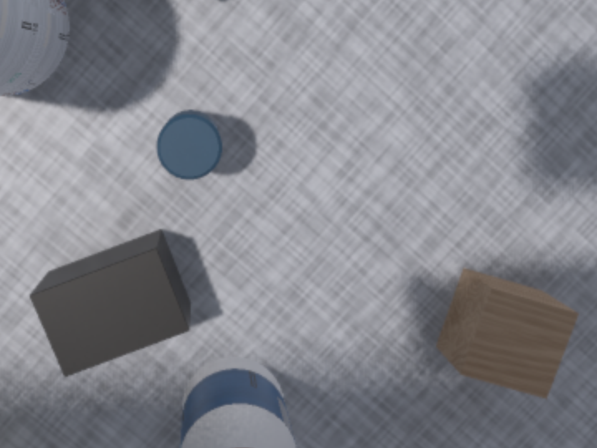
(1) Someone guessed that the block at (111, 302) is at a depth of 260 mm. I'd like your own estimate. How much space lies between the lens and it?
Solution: 305 mm
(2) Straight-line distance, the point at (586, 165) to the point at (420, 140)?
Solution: 70 mm
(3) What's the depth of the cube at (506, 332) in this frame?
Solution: 329 mm
